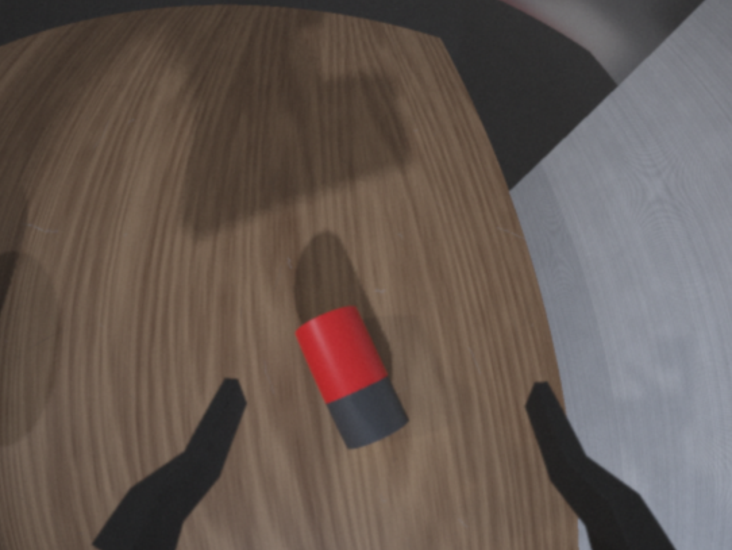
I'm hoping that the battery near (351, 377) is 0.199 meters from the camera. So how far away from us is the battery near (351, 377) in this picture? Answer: 0.141 meters
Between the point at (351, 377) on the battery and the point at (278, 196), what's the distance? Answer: 0.123 meters
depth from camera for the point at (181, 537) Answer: 0.114 meters
